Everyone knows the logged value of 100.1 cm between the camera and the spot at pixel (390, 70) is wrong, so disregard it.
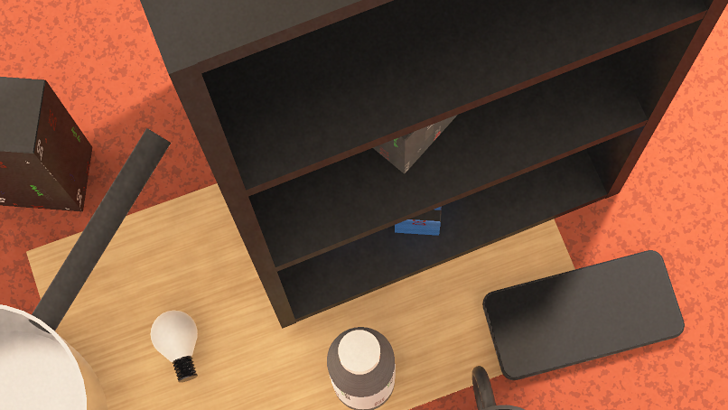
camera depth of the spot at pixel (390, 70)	77.8 cm
